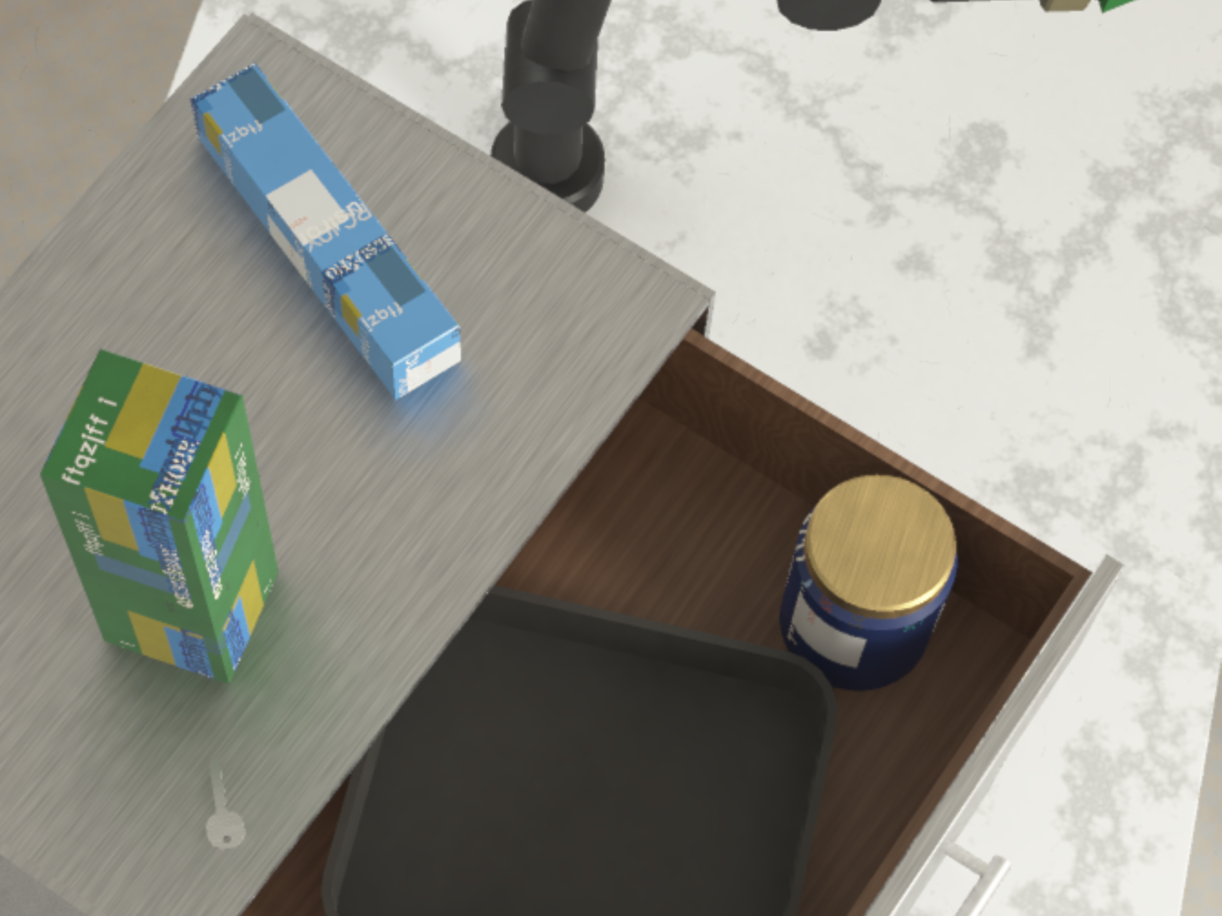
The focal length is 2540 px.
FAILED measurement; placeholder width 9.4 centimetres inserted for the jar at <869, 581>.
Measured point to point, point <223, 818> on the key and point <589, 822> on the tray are 23.2 centimetres apart.
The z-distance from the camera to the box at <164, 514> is 112.6 centimetres.
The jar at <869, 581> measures 8.3 centimetres across.
